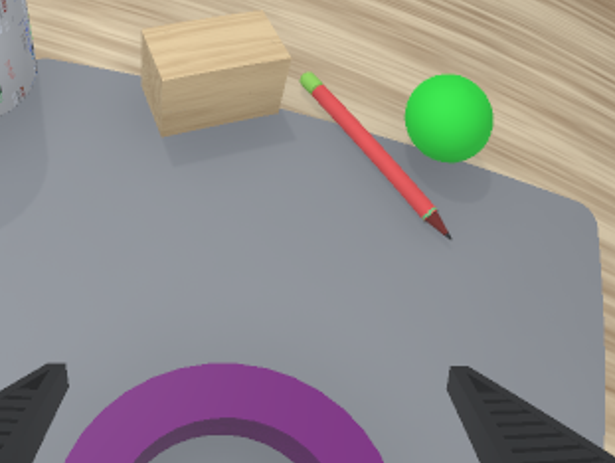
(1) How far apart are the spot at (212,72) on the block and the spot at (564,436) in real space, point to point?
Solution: about 20.6 centimetres
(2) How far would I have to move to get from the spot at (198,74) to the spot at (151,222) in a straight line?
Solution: about 6.6 centimetres
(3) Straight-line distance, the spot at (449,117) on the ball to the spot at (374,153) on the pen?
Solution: about 3.9 centimetres
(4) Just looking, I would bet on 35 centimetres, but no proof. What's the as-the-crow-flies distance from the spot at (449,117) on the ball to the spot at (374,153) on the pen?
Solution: about 3.9 centimetres
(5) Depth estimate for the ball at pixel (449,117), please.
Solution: about 28 centimetres
